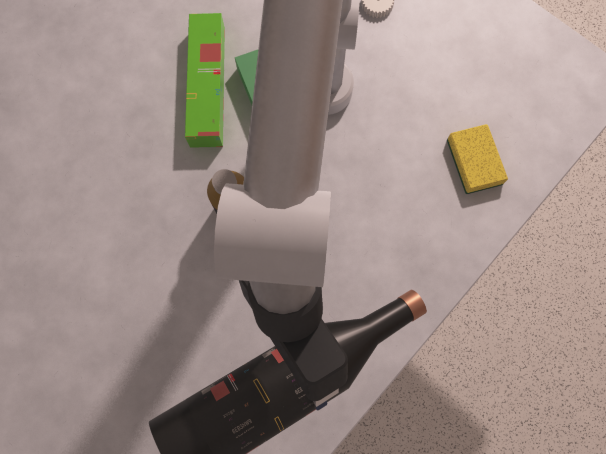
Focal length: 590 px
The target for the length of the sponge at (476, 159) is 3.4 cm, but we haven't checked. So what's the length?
Around 9.2 cm, longest side.
